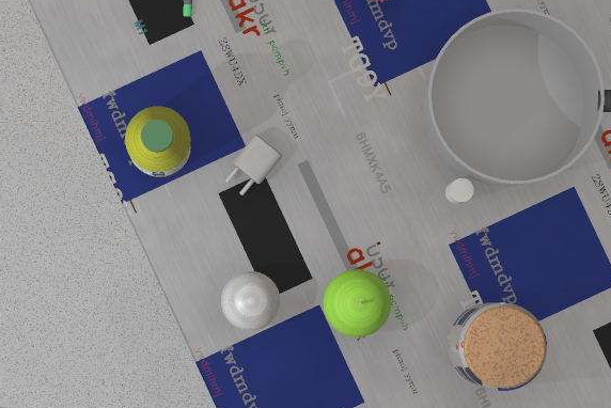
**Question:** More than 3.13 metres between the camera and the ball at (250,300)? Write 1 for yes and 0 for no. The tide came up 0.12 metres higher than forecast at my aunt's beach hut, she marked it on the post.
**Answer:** 0

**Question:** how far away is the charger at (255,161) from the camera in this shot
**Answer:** 2.41 metres

